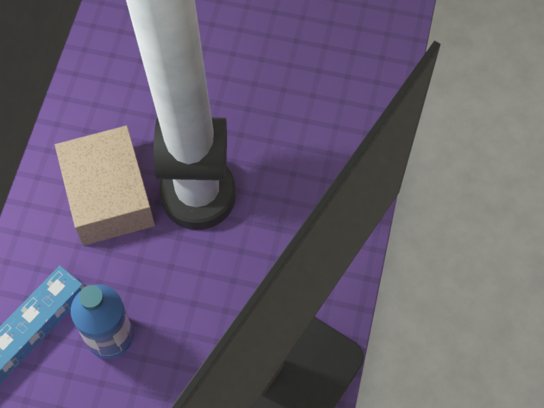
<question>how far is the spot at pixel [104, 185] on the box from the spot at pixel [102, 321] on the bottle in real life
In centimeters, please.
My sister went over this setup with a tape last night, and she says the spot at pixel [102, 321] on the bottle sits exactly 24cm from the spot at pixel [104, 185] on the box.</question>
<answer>24cm</answer>
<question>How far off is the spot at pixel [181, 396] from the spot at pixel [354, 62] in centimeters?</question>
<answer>86.4cm</answer>
